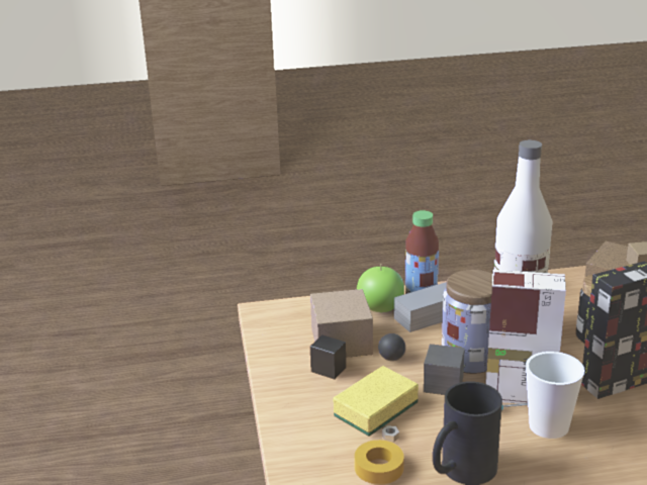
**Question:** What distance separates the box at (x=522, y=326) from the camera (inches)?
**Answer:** 47.8 in.

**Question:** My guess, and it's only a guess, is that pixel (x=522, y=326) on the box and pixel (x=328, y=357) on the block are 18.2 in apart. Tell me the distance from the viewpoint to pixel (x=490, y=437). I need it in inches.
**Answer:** 43.5 in.

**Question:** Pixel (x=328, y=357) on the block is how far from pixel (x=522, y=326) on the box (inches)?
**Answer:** 10.8 in.

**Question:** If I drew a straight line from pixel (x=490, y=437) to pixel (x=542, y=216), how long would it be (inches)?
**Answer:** 13.8 in.

